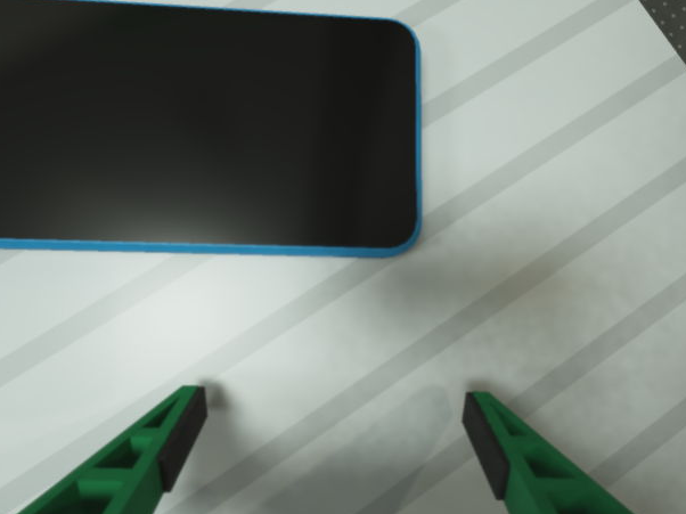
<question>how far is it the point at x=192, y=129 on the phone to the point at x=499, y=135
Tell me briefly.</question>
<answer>I get 9.3 cm.</answer>
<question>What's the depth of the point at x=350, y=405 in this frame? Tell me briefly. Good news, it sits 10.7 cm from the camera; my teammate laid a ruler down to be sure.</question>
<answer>10.7 cm.</answer>
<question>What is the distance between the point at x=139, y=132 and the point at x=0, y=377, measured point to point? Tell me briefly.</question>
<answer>I get 7.6 cm.</answer>
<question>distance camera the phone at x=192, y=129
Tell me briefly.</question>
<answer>10.4 cm from the camera.</answer>
